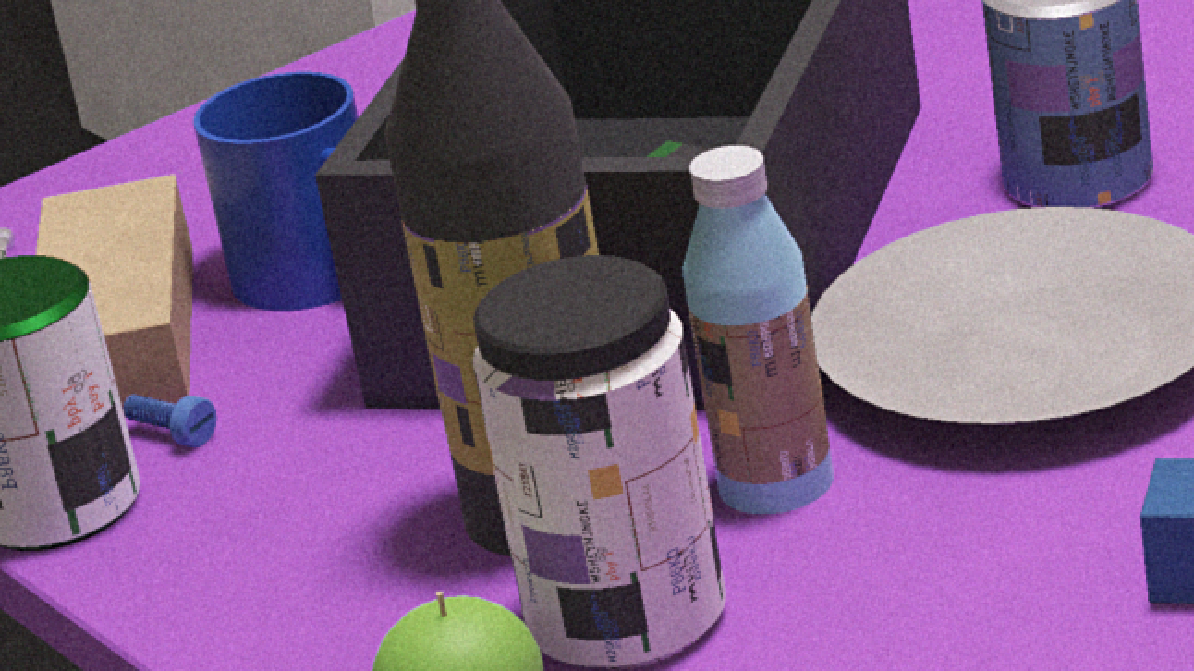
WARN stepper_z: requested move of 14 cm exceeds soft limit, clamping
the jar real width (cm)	8
